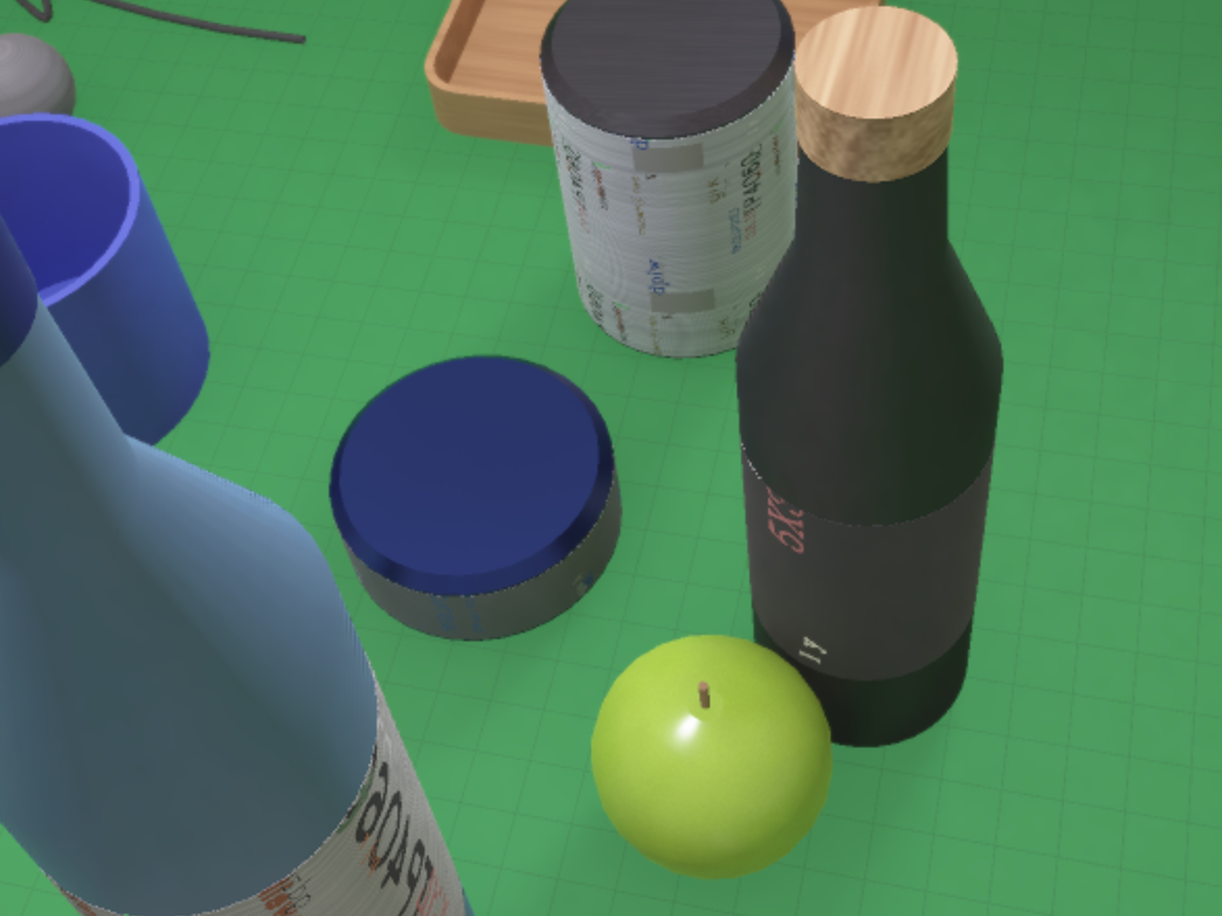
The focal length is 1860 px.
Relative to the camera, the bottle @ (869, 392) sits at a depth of 39.2 centimeters.
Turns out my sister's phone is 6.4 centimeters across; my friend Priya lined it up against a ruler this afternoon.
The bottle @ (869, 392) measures 5.8 centimeters across.
